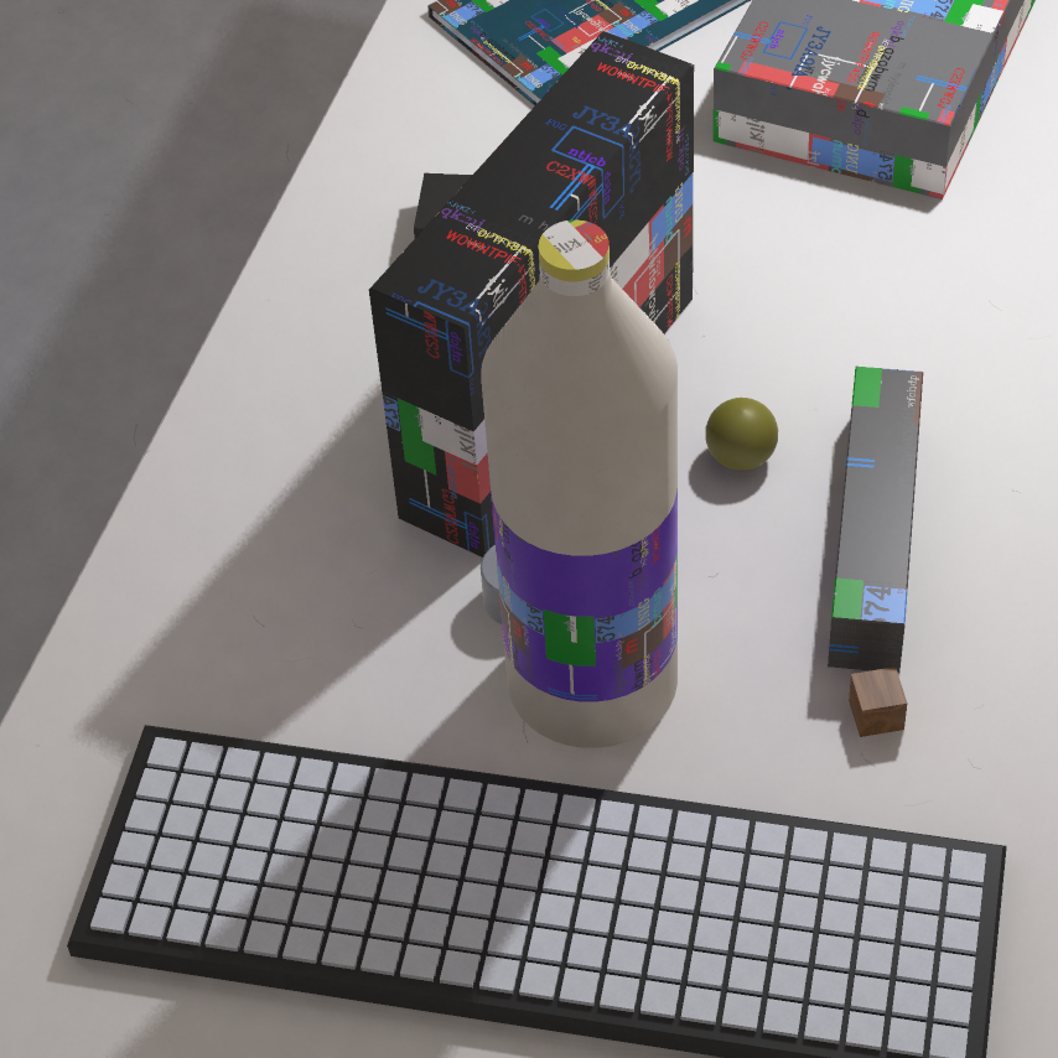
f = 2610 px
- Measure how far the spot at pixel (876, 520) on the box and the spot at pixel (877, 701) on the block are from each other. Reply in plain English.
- Measured in 3D, the distance from the spot at pixel (876, 520) on the box to the spot at pixel (877, 701) on the block is 103 mm.
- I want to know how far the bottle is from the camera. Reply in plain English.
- The camera is separated from the bottle by 1167 mm.
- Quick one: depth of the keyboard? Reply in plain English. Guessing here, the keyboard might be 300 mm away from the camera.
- The camera sees the keyboard at a depth of 1242 mm.
